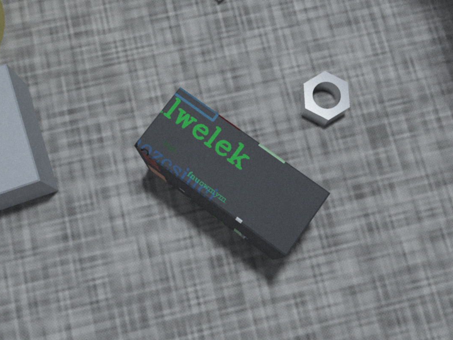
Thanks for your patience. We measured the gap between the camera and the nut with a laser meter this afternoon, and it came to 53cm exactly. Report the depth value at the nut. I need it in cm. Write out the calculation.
Distance from the camera = 53.0 cm (your figure)
No estimate is needed, so the answer is 53.0 cm.
